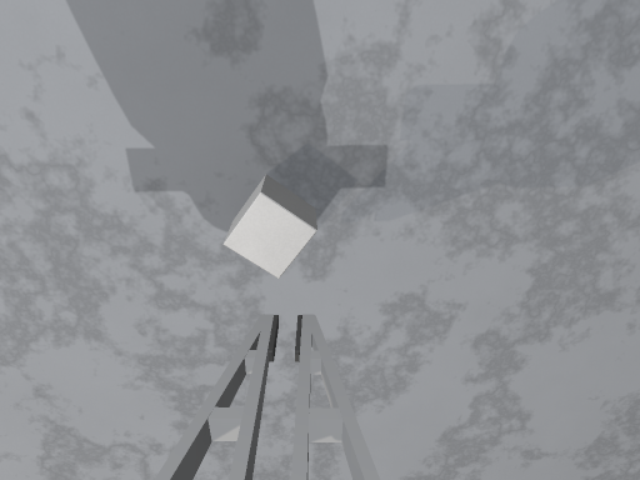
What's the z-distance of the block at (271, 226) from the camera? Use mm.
145
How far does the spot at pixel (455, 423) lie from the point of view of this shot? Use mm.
224
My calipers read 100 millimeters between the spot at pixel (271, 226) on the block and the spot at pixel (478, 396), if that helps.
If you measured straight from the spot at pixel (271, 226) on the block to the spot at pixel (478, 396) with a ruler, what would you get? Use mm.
100
